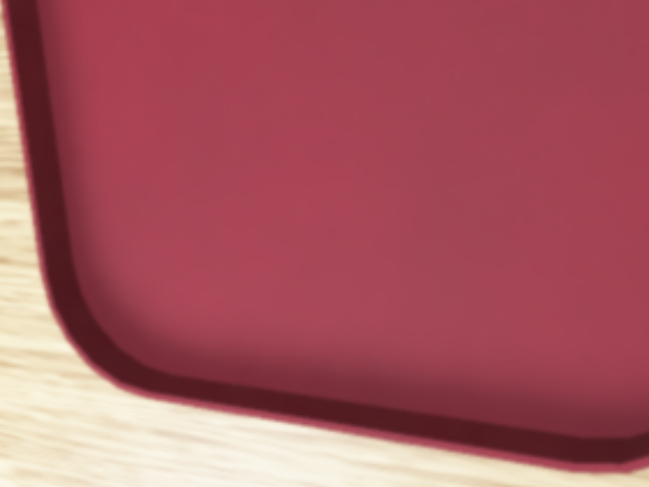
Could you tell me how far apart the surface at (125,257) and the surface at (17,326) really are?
5.3 cm
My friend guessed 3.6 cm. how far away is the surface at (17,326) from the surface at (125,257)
5.3 cm
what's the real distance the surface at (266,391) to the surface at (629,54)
11.4 cm
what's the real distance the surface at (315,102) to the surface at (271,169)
2 cm
